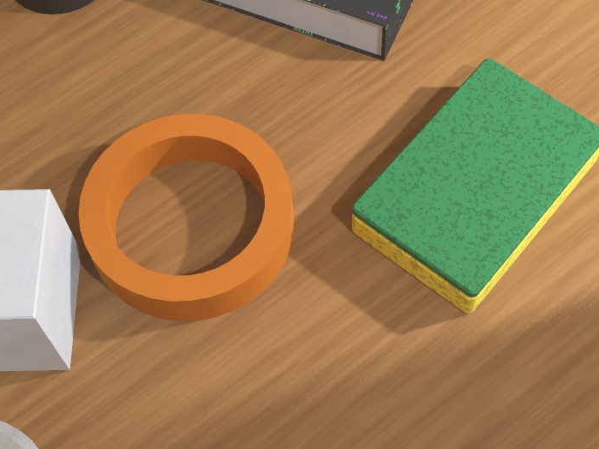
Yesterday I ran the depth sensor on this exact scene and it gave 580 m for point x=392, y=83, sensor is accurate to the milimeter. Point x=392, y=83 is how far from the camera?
About 580 millimetres, going by the photo. Is 580 m a typo?
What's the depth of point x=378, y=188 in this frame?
521 millimetres
